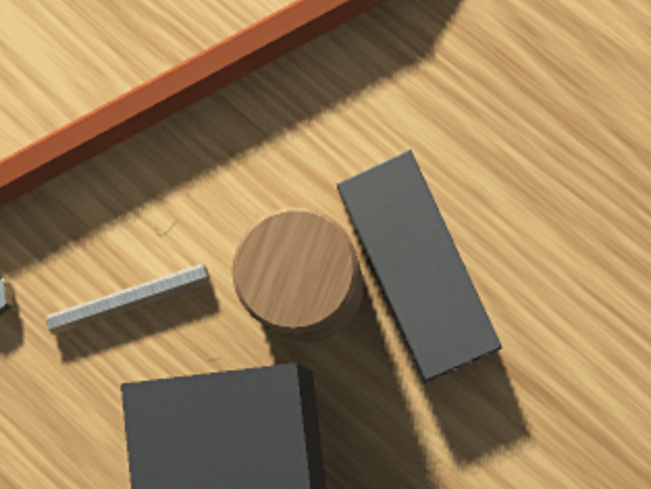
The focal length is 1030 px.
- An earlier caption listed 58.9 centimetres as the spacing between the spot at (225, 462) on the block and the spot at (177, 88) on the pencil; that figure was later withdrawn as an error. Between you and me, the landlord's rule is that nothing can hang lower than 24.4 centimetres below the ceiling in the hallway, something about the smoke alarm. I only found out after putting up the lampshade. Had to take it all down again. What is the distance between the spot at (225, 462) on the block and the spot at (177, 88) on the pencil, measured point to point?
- 9.2 centimetres
